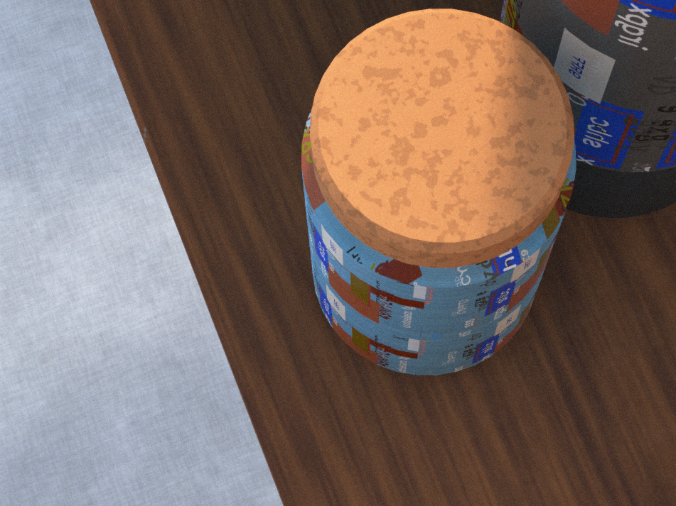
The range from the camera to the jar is 36.4 cm.
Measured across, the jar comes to 6.5 cm.
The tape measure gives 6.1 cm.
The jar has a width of 6.1 cm.
